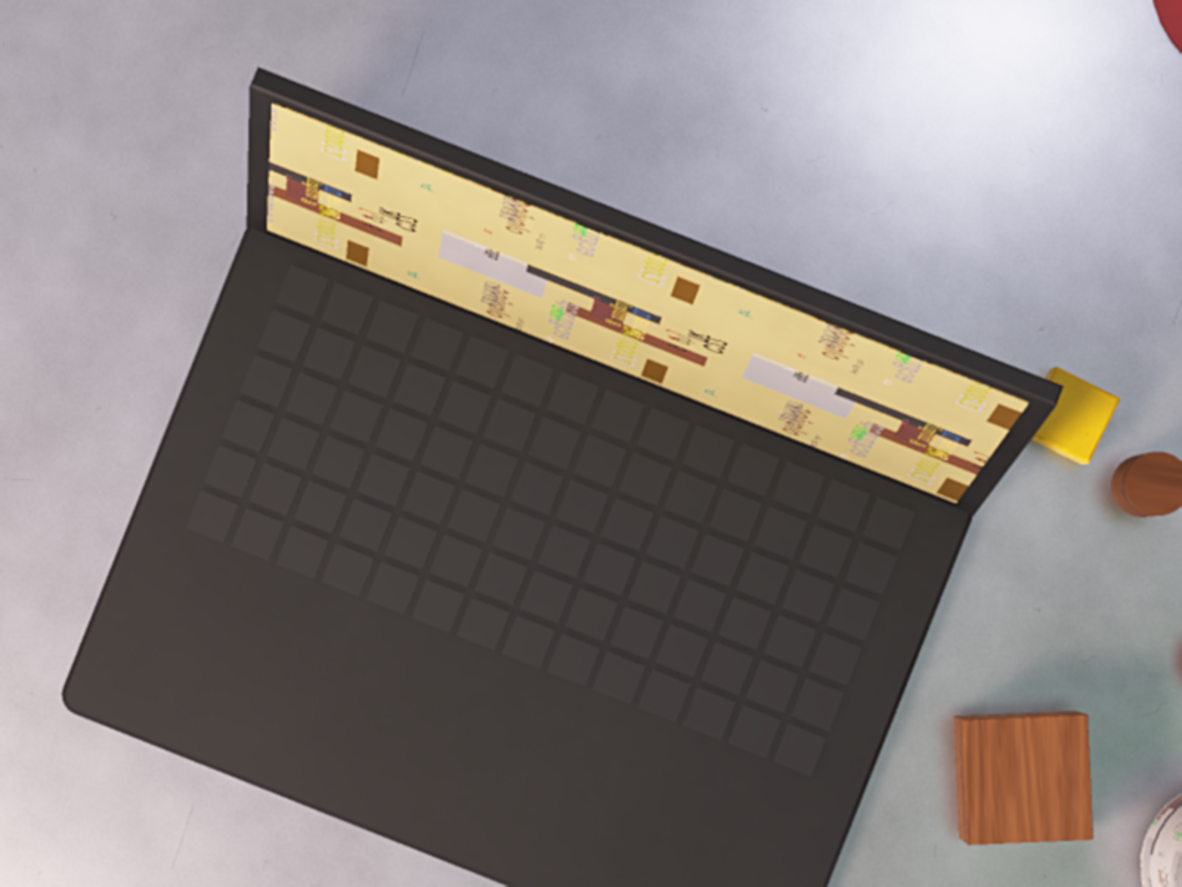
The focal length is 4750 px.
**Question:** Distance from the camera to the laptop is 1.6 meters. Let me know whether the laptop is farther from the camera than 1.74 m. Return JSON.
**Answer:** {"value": false}

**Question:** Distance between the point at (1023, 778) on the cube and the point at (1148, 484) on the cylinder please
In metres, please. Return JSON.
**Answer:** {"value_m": 0.11}

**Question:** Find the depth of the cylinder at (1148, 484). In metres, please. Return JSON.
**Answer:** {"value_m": 1.57}

